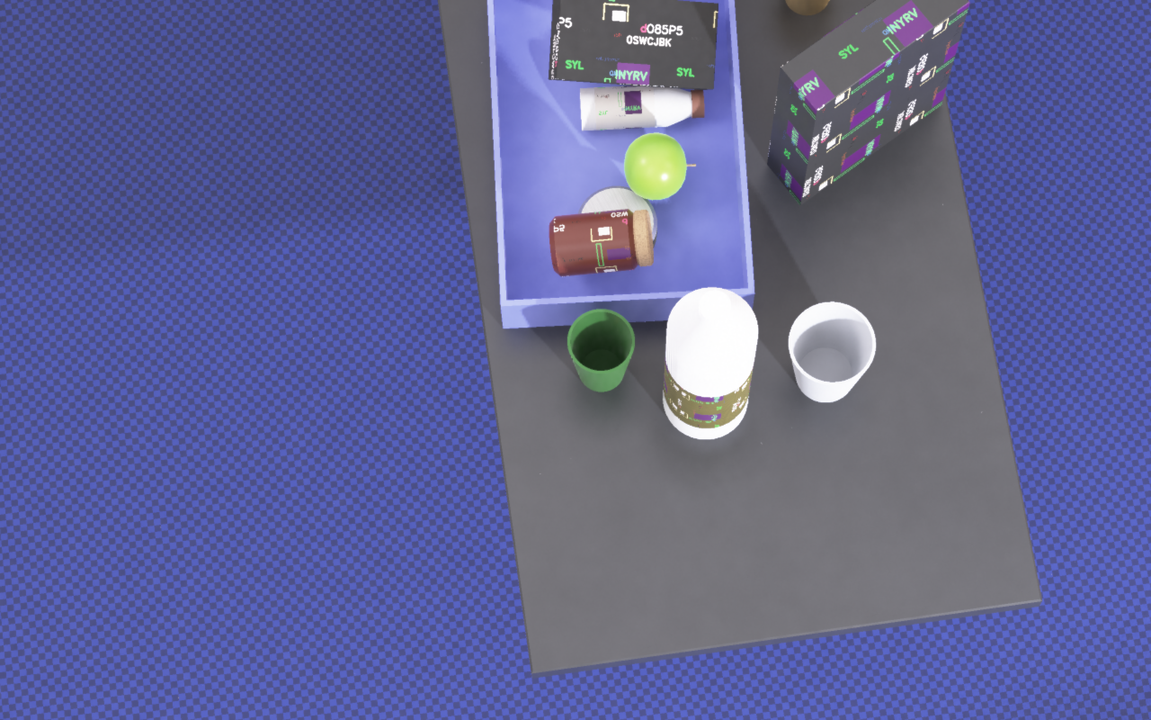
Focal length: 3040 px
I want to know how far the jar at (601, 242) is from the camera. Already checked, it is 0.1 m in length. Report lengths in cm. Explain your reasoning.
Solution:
Physical size = 10.0 cm (as stated)
Opposite edges: (550, 247), (651, 237)
Size in the image = sqrt((651 - 550)^2 + (247 - 237)^2) = 101 px
Distance = focal length * physical size / size in the image = 3040 * 10.0 / 101 = 301.0 cm
